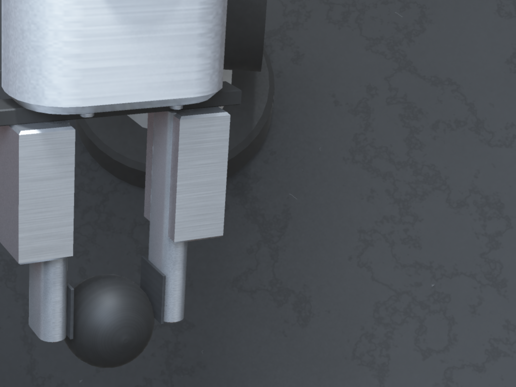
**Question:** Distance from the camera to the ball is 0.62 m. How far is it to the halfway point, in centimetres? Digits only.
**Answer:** 31

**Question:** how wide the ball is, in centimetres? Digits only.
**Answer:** 3.9

